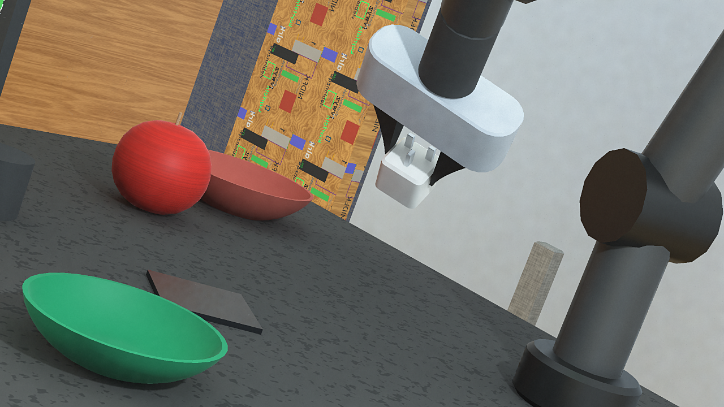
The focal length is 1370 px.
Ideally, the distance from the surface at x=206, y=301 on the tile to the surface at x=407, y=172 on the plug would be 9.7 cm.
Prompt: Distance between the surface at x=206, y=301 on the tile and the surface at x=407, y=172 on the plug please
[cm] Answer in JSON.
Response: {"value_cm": 34.3}

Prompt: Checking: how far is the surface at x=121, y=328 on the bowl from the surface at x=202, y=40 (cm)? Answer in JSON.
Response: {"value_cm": 77.7}

